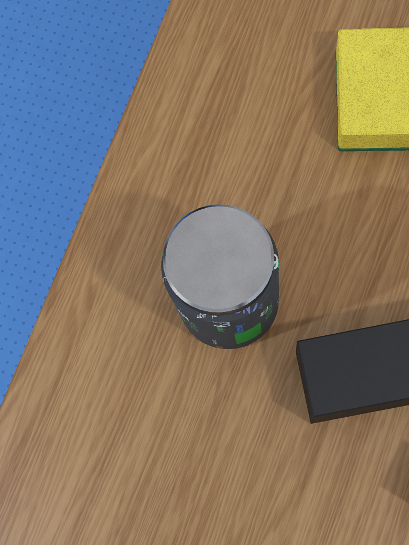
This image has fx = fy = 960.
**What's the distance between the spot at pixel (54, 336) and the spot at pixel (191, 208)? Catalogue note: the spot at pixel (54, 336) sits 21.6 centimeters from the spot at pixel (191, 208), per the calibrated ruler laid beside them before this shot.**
It comes to 21.6 centimeters.

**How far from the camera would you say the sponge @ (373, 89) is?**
It's 107.1 centimeters away.

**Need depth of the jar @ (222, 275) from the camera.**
Depth: 88.8 centimeters.

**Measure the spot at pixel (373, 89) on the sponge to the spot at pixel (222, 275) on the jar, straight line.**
It comes to 32.6 centimeters.

